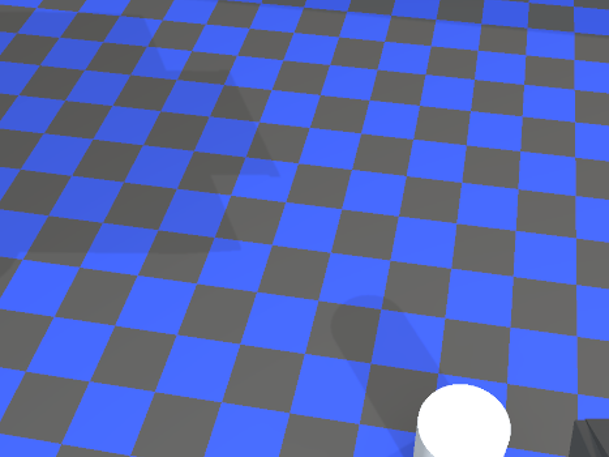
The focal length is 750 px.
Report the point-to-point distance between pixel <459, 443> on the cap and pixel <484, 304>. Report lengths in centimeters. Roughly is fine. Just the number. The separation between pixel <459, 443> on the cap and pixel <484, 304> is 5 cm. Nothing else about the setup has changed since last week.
5
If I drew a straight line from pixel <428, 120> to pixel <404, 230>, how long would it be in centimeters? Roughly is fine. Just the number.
5
